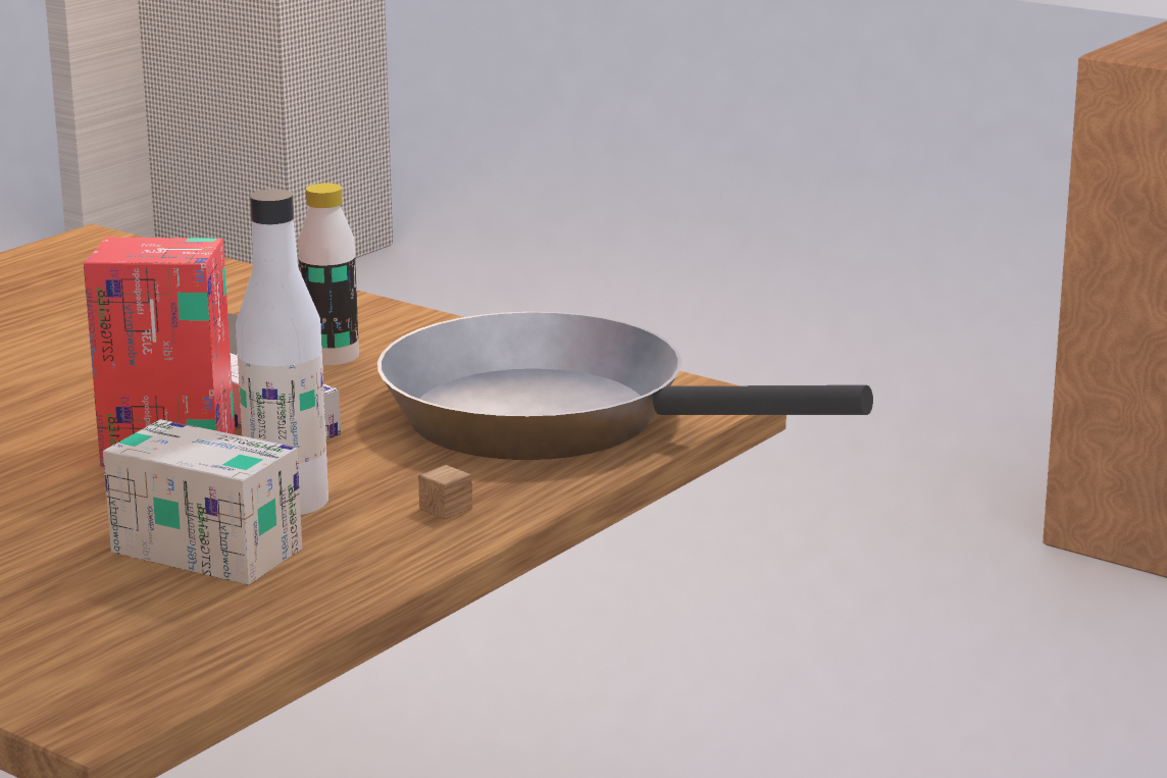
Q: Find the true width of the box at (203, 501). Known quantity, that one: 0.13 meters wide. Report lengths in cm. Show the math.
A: Physical span = 13.0 cm (given)
Answer: 13.0 cm
